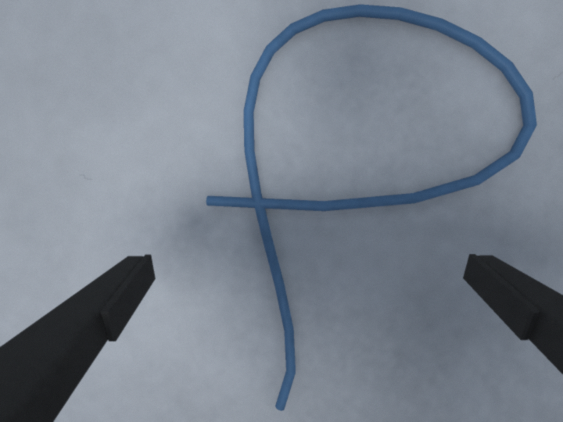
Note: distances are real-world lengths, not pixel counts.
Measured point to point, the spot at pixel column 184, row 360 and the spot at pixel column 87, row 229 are 8.7 cm apart.
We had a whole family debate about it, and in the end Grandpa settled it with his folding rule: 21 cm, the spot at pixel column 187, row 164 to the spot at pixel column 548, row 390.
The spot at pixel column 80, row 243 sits 16.5 cm from the camera.
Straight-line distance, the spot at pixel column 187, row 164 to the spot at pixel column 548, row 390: 21 cm.
